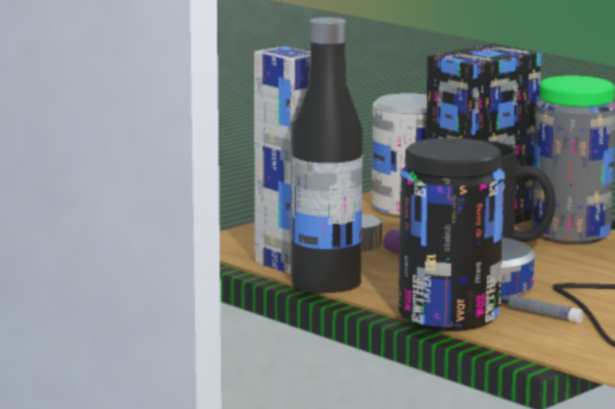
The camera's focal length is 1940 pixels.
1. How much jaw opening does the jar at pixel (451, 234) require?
0.08 meters
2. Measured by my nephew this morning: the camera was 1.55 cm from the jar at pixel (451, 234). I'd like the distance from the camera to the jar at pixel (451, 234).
It looks closer to 1.55 meters, so I'd double-check that 1.55 cm.
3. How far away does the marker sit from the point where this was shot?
1.61 meters
